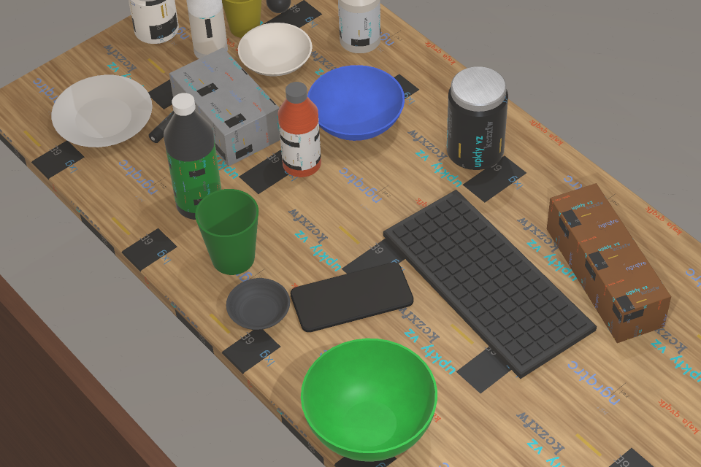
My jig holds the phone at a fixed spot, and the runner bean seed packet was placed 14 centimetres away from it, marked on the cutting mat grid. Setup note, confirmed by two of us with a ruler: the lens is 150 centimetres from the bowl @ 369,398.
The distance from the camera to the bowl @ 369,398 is 150 centimetres.
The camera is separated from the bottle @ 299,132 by 164 centimetres.
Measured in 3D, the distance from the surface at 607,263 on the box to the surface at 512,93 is 96 centimetres.
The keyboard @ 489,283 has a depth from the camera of 158 centimetres.
